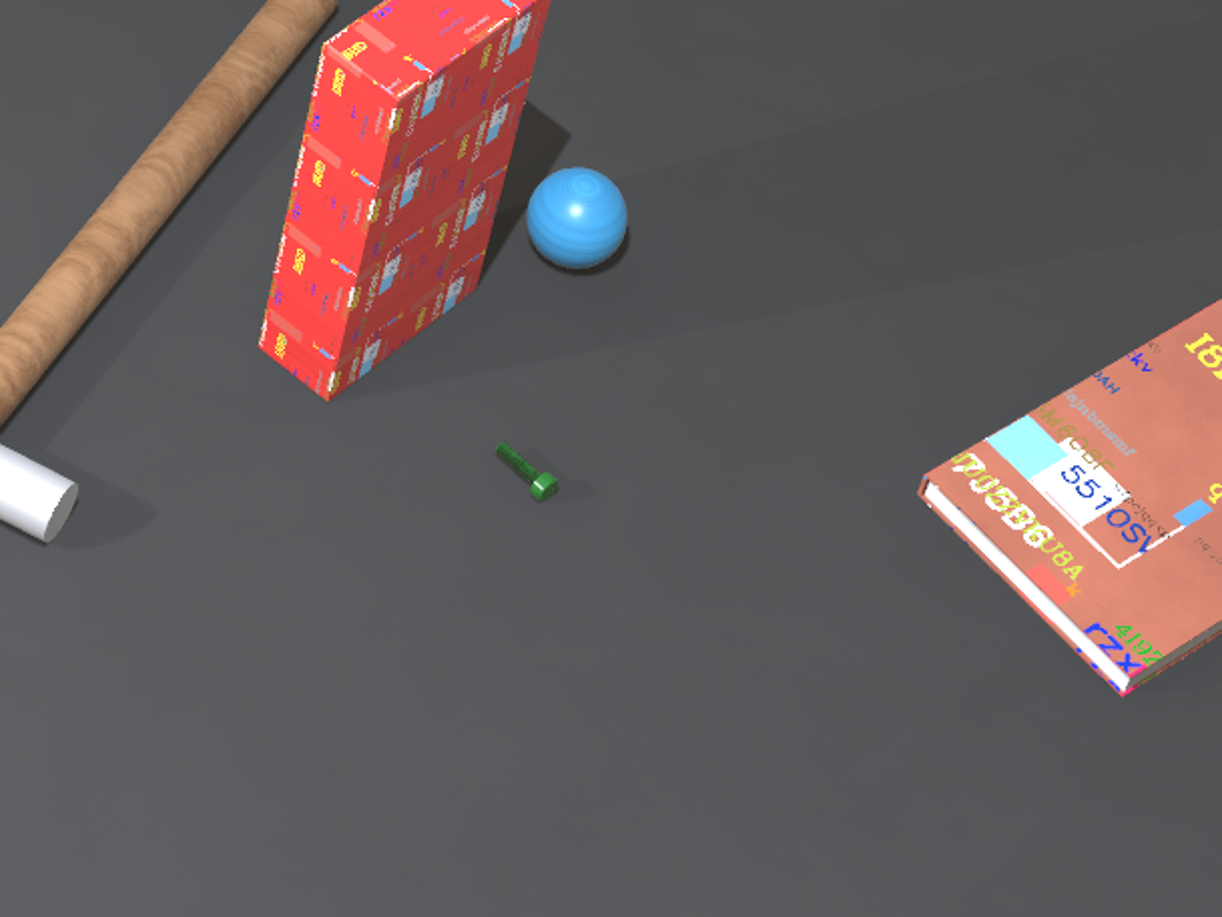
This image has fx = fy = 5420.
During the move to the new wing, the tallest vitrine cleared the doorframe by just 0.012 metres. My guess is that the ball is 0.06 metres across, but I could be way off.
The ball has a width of 0.04 metres.
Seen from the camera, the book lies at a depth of 2.28 metres.
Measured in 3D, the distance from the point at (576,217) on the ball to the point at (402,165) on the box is 0.15 metres.
